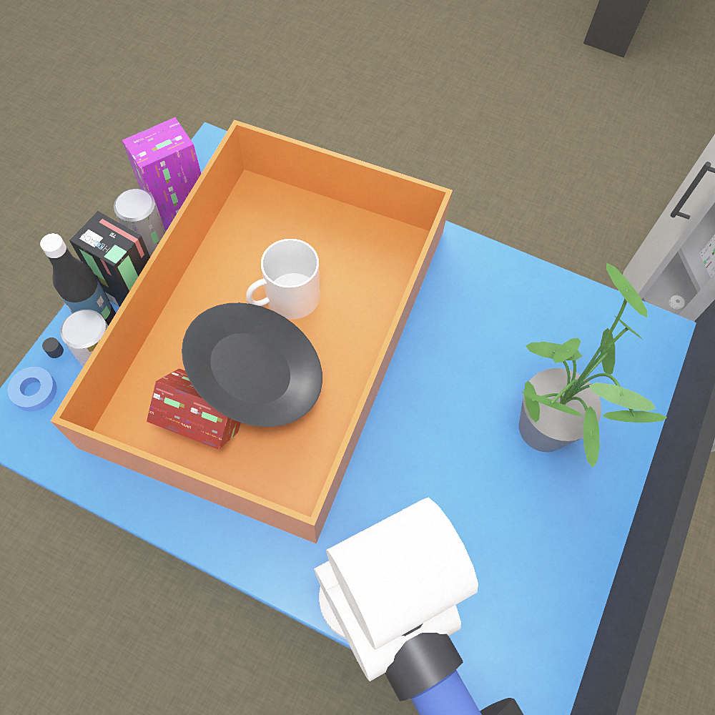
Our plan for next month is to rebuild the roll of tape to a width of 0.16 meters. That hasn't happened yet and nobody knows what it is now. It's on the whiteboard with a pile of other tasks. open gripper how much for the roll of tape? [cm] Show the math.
Depth ≈ 115.2 cm
Edges: (16, 405), (48, 373)
Apparent span = sqrt((48 - 16)^2 + (405 - 373)^2) = 45 px
Focal length ≈ 730 px
Actual span = depth * apparent span / focal length = 115.2 * 45 / 730 = 7.1 cm
